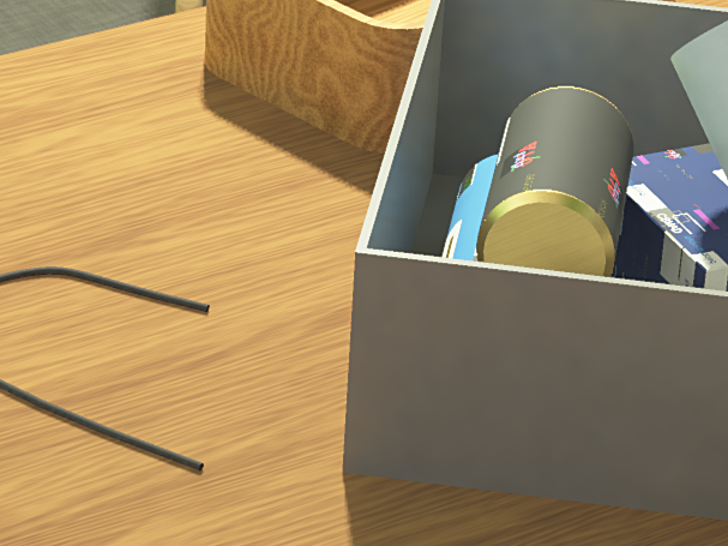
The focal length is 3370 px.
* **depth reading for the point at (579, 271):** 1.6 m
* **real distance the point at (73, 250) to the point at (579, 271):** 0.3 m
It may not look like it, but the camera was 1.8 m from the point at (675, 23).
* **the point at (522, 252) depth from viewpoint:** 1.6 m
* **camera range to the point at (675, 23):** 1.8 m
